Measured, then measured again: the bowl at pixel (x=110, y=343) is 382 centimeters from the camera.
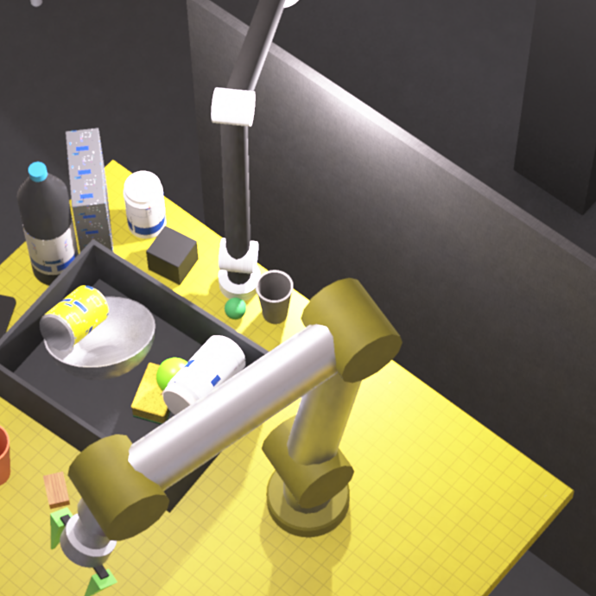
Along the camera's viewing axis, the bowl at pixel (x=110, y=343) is 382 centimeters out.
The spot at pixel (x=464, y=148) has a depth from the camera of 517 centimeters.
